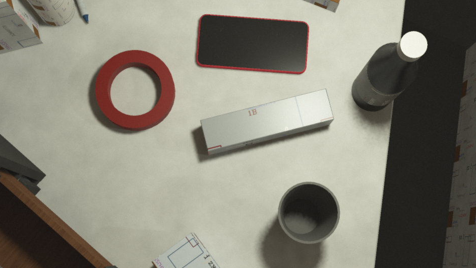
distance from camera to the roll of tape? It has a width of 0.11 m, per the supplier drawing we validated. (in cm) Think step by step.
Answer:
Physical size = 11.0 cm (your figure)
Edges: (100, 107), (170, 72)
Apparent size = √((170 - 100)² + (107 - 72)²) = 78 px
Focal length ≈ 720 px
Depth = focal length · physical size / apparent size = 720 · 11.0 / 78 = 101.5 cm
